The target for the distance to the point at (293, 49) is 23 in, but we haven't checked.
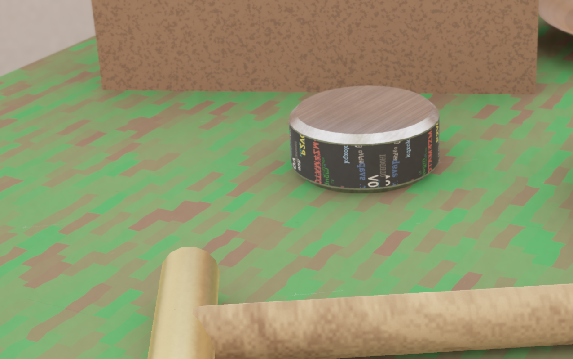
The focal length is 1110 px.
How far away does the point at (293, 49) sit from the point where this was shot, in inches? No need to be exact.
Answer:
30
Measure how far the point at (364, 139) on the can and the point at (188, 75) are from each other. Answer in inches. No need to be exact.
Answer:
9
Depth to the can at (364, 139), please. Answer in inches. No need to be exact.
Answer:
23
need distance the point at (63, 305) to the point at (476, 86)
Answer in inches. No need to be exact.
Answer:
13
